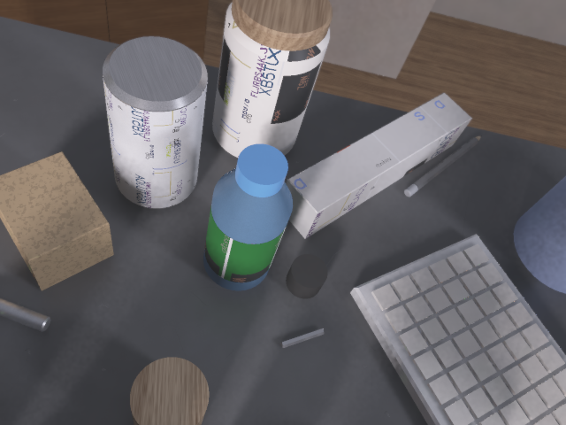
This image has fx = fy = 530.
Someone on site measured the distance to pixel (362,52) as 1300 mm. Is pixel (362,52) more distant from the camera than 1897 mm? no
